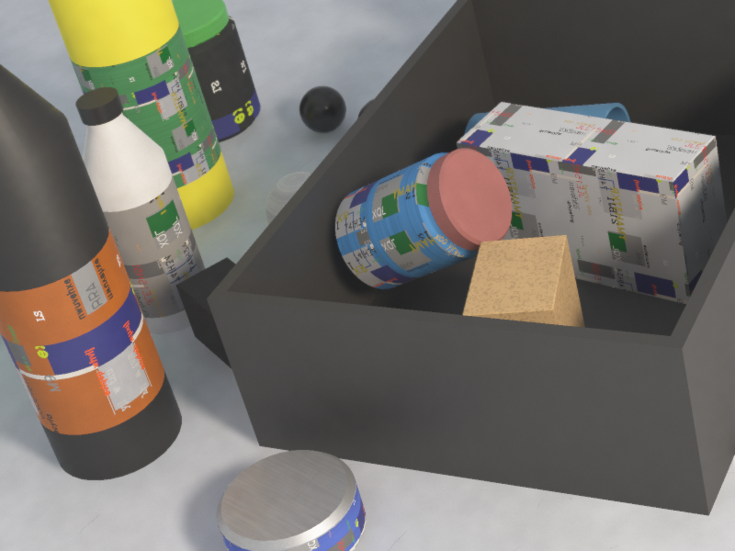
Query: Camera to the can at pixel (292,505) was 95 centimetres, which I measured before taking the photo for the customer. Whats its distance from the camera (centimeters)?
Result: 95 cm, as you mentioned.
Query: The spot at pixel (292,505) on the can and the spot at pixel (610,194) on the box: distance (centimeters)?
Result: Straight line: 29.4 cm.
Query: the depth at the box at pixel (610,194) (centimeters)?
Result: Depth: 105.5 cm.
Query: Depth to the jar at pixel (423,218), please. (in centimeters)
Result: That's 102.8 cm.
